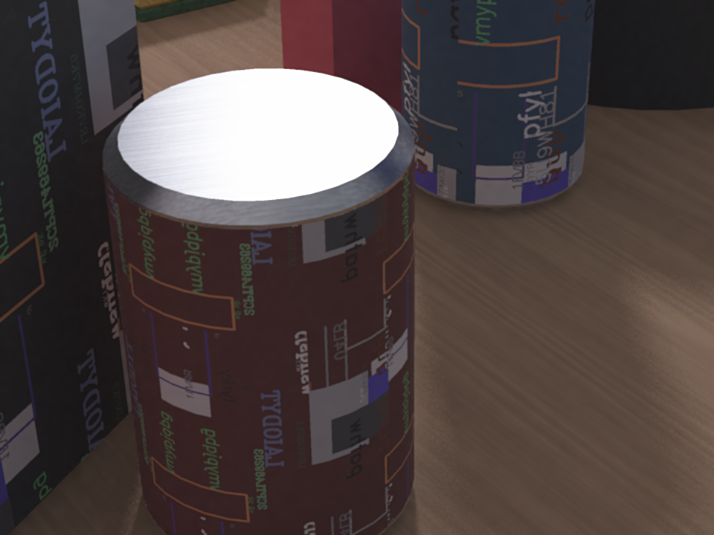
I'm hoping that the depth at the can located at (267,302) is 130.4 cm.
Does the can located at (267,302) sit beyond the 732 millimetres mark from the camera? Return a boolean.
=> false
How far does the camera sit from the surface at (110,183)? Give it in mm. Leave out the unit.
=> 359
